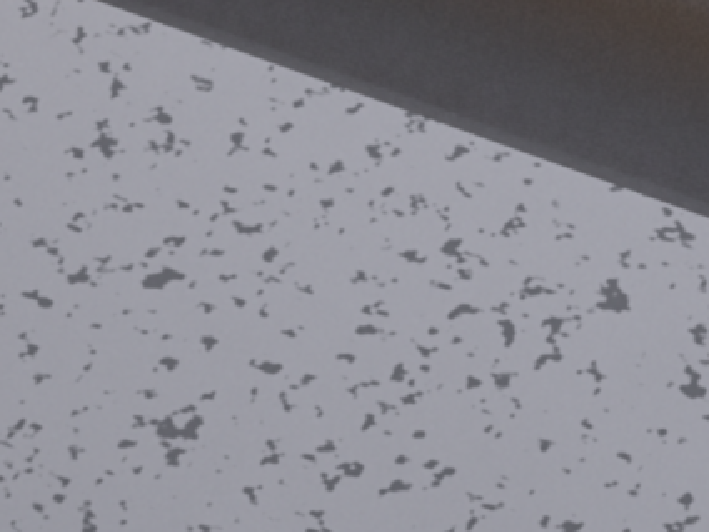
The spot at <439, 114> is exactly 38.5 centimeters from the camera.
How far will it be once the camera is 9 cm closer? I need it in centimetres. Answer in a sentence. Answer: It works out to 29.5 cm.
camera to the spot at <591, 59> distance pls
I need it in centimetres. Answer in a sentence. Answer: The depth is 36.4 cm.
